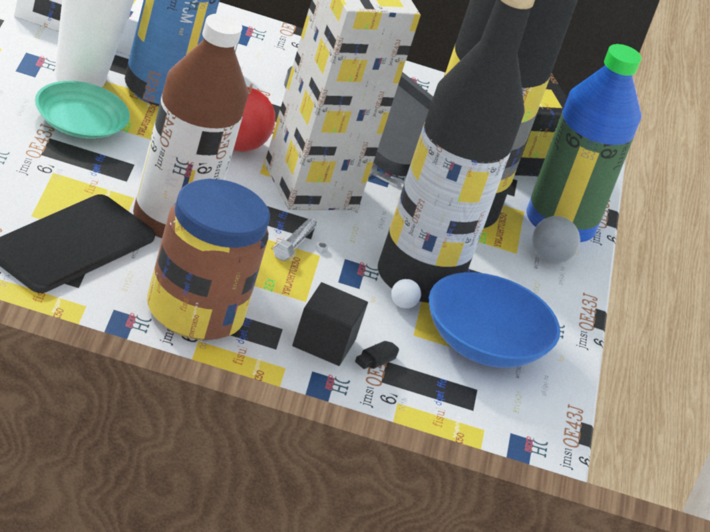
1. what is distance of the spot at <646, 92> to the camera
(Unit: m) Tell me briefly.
Close to 3.8 metres.
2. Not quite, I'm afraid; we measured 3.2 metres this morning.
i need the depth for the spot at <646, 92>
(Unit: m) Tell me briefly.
3.2 metres.
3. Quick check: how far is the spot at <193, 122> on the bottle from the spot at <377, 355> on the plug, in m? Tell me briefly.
Straight line: 0.2 metres.
